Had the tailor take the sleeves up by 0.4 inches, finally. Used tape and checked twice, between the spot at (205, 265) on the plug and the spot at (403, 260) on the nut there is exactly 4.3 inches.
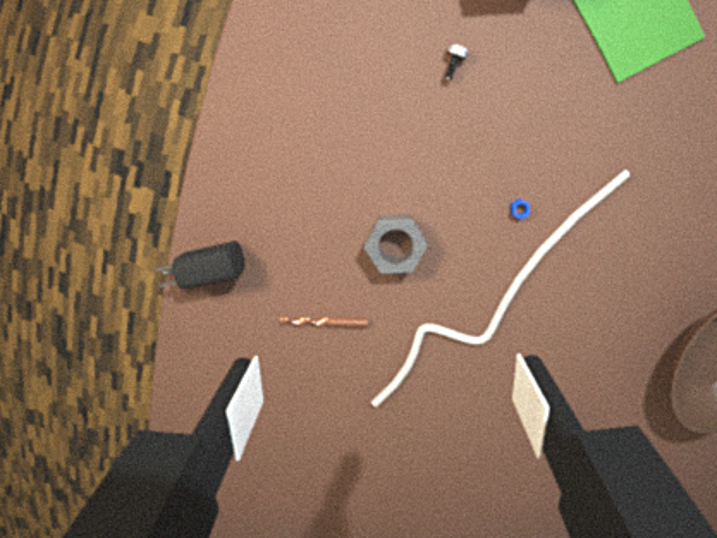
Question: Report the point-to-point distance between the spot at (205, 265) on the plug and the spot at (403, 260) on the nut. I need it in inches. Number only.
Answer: 4.3

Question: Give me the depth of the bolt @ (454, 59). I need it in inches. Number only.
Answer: 9.7

